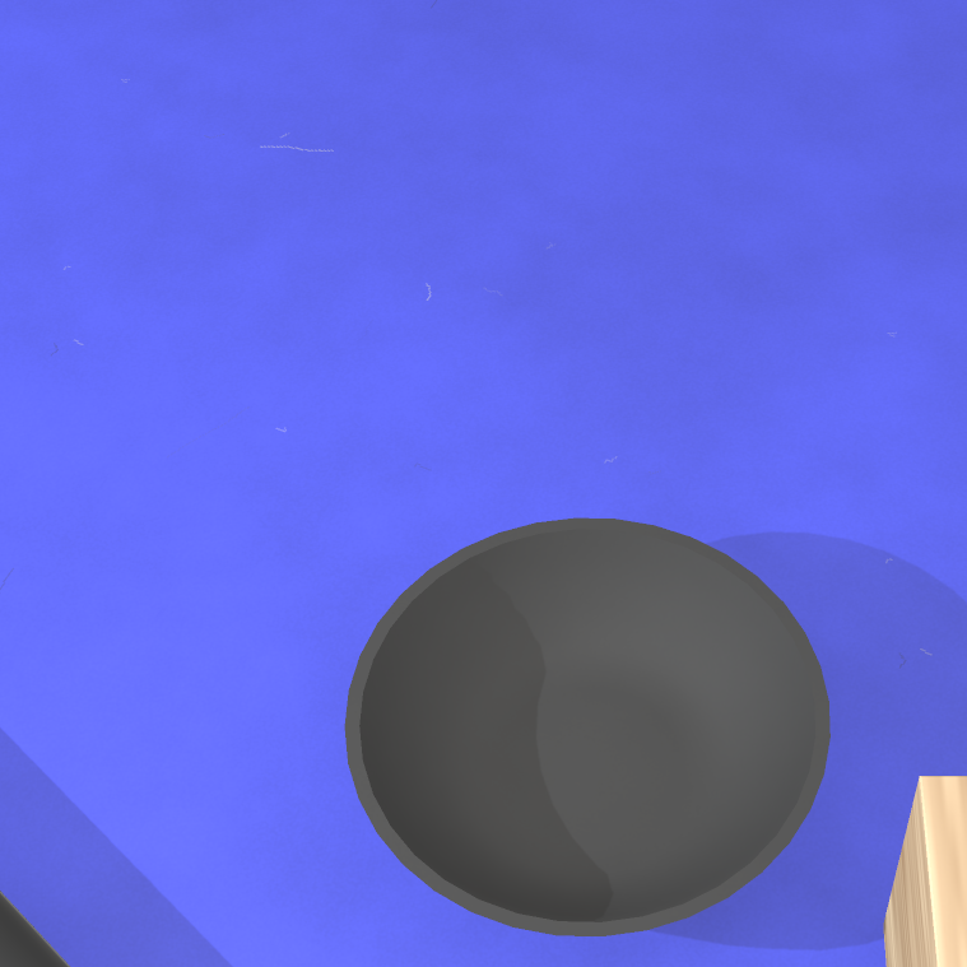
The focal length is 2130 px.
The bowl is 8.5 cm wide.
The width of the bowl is 8.5 cm.
